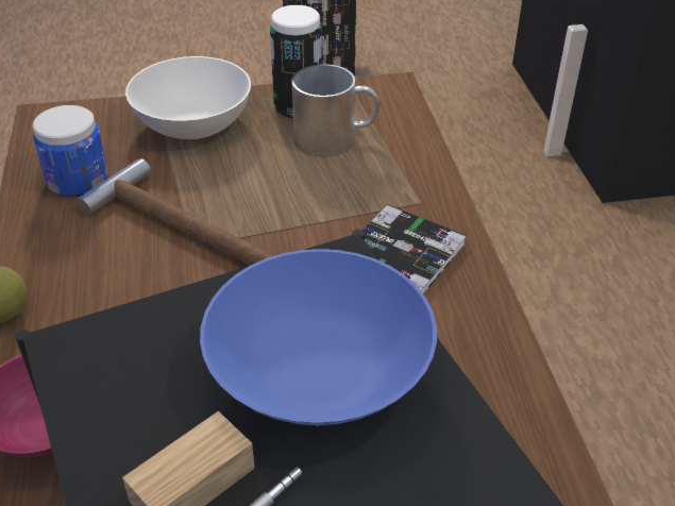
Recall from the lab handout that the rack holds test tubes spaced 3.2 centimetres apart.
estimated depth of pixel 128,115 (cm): 130.7
